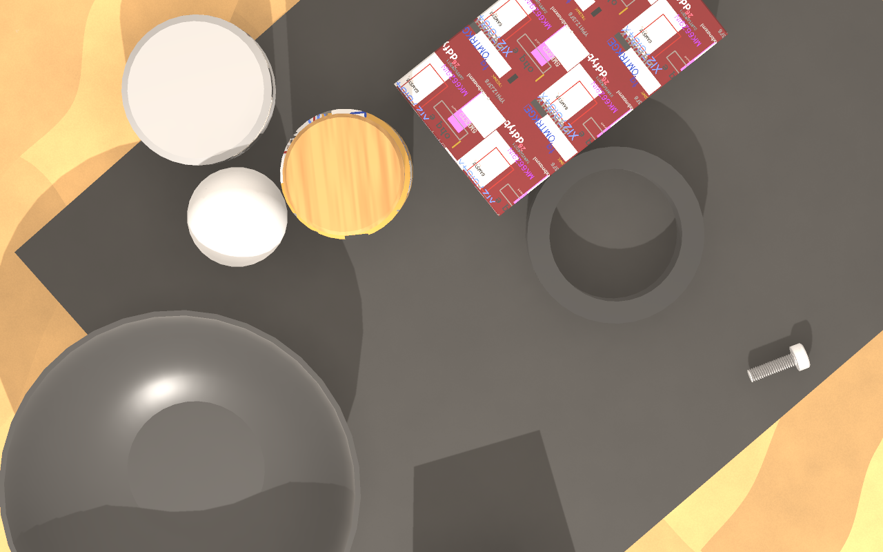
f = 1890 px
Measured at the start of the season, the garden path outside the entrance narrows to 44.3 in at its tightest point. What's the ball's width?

About 2.2 in across.

